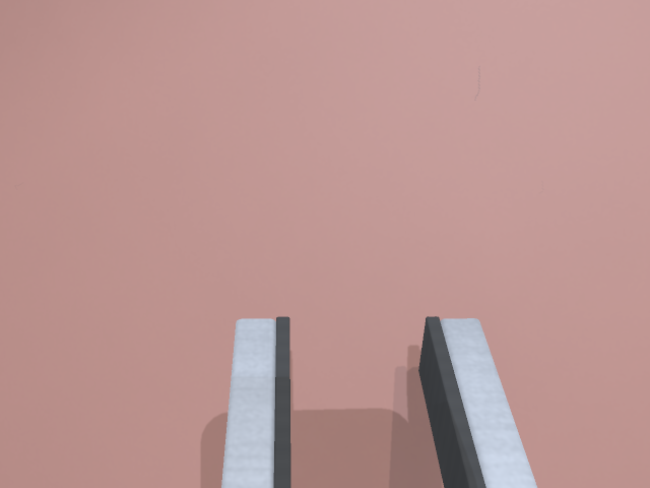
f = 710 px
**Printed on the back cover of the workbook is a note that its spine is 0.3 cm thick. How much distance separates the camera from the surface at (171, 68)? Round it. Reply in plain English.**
Roughly 13 cm from the viewpoint.

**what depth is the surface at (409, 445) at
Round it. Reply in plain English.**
Roughly 12 cm from the viewpoint.

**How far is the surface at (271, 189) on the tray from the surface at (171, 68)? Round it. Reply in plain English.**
It's about 3 cm.

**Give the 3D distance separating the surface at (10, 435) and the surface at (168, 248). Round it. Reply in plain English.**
Roughly 5 cm in a straight line.

